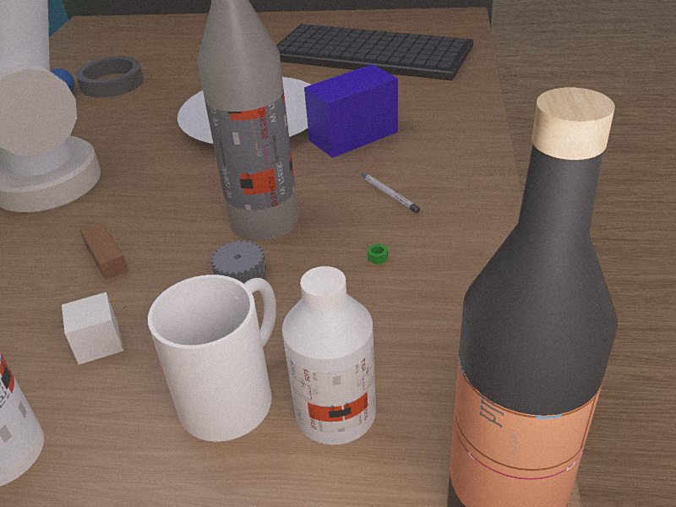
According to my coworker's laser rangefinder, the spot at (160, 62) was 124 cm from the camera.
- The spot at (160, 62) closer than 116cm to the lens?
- no
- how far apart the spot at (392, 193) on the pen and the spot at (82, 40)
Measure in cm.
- I get 84.1cm.
